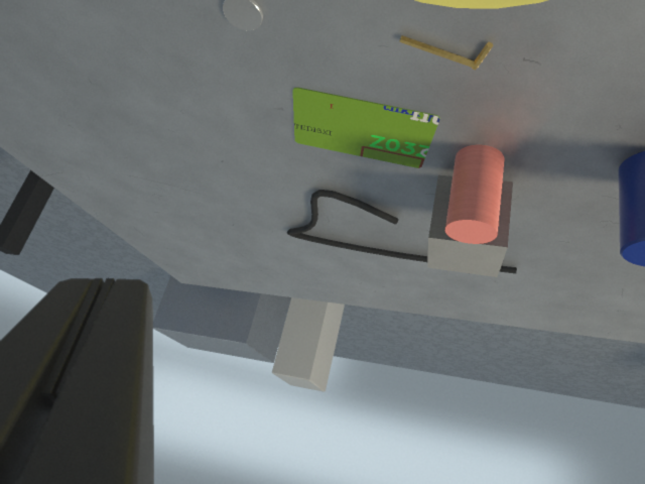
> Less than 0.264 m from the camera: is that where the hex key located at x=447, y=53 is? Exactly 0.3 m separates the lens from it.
No
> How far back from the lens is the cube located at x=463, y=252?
0.405 m
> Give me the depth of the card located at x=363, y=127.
0.384 m
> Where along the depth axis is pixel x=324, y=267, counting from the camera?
0.673 m
